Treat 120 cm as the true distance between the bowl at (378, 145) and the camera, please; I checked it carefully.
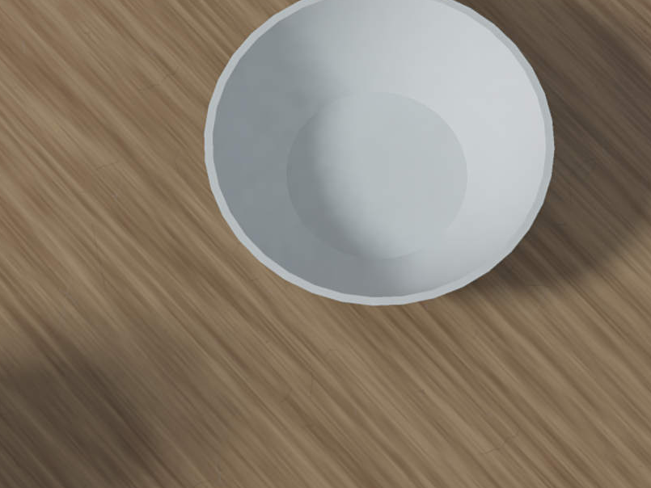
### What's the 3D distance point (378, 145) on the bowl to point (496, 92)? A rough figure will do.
roughly 6 cm

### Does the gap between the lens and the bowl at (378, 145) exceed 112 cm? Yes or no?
yes

